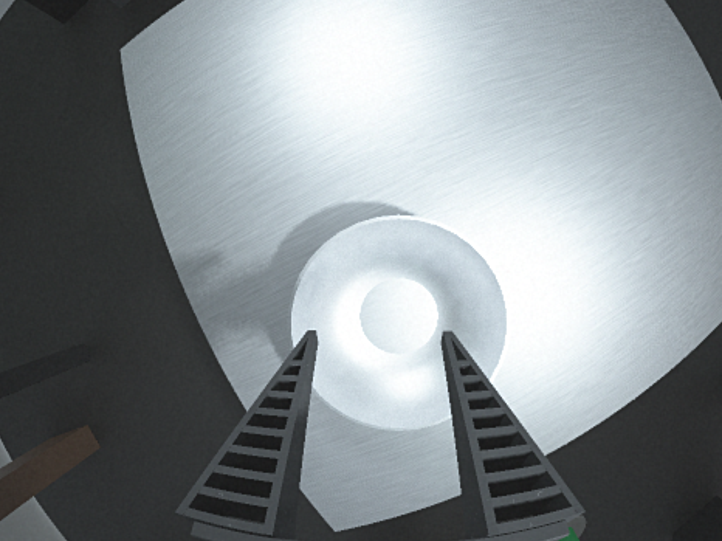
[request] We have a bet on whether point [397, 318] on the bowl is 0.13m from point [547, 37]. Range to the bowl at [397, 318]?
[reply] ~0.316m
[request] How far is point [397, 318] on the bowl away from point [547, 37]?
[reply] ~0.364m
